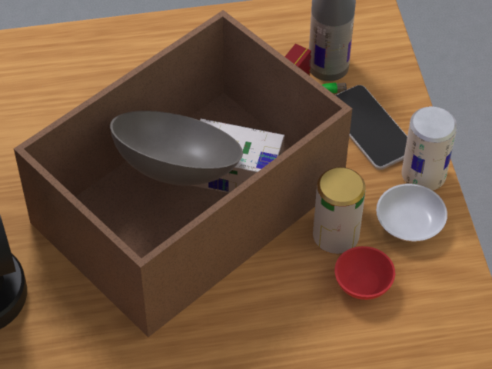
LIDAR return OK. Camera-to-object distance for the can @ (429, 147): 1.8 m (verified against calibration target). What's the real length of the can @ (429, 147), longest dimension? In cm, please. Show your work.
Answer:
Distance from the camera ≈ 180.0 cm (from the question)
Edges: (420, 184), (437, 107)
Size in pixels = √((437 − 420)² + (184 − 107)²) = 79 px
Focal length ≈ 1260 px
Real size = distance from the camera × size in pixels / focal length = 180.0 × 79 / 1260 = 11.3 cm
